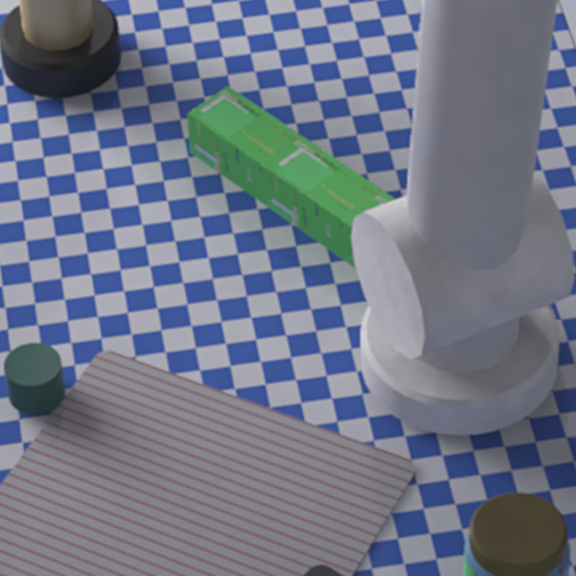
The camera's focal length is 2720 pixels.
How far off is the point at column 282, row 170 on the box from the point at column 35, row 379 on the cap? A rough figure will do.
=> 25 centimetres
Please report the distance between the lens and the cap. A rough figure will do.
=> 182 centimetres
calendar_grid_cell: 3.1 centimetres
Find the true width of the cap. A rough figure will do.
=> 4 centimetres
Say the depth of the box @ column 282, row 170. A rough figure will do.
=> 194 centimetres
